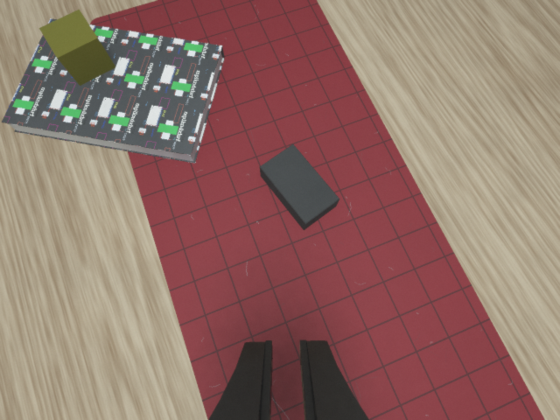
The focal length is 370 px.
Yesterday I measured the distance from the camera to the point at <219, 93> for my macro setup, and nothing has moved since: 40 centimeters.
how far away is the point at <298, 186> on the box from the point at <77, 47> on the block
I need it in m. About 0.245 meters.
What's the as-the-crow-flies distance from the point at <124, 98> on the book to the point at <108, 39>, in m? About 0.078 meters.
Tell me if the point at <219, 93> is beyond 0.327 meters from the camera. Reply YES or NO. YES.
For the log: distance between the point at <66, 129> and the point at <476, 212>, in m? About 0.415 meters.
